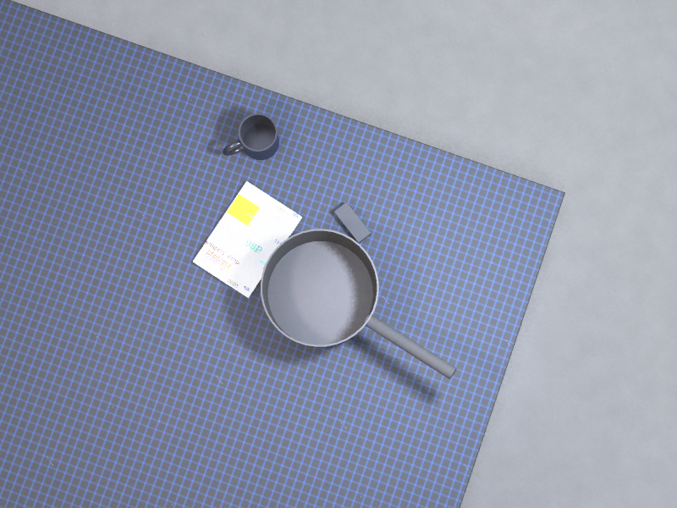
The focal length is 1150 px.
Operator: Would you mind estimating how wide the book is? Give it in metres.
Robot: 0.11 metres
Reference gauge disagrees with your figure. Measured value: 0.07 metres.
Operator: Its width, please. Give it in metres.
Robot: 0.07 metres
